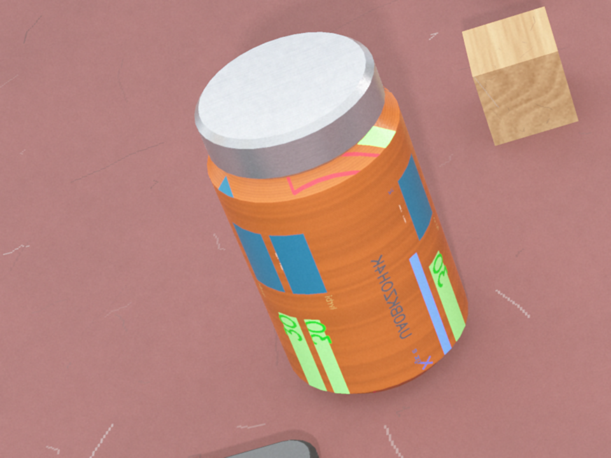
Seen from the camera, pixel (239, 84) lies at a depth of 62 centimeters.
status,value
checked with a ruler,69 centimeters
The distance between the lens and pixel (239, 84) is 69 centimeters.
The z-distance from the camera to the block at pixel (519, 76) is 80 centimeters.
